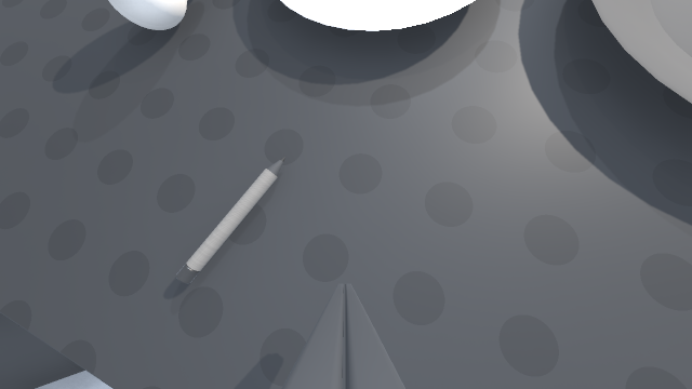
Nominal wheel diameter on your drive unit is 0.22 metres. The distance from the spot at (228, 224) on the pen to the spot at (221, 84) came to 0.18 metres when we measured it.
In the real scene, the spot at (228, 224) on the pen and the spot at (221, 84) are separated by 0.18 metres, point to point.
